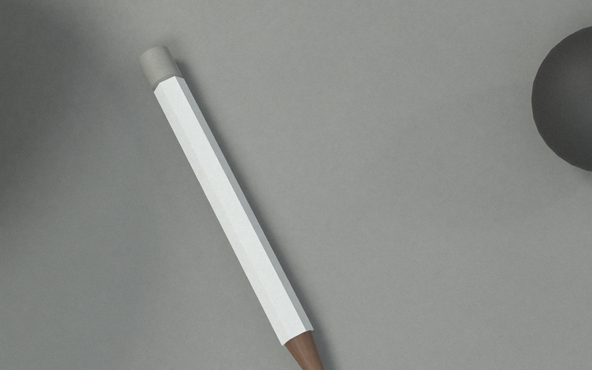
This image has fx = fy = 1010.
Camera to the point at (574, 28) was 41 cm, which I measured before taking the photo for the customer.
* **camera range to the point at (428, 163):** 39 cm
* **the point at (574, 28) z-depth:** 41 cm
